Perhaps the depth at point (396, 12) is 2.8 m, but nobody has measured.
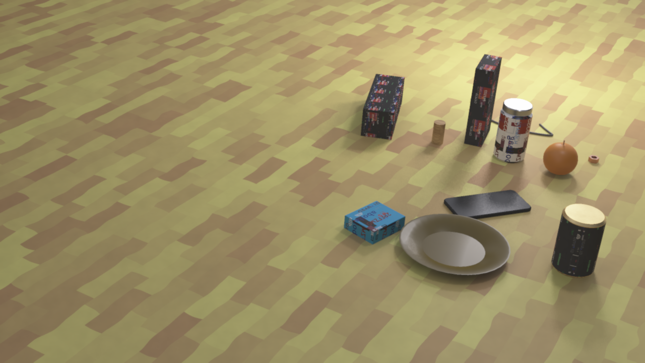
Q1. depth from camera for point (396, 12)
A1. 2.76 m

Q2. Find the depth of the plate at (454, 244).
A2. 1.62 m

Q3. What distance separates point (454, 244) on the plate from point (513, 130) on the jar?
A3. 0.37 m

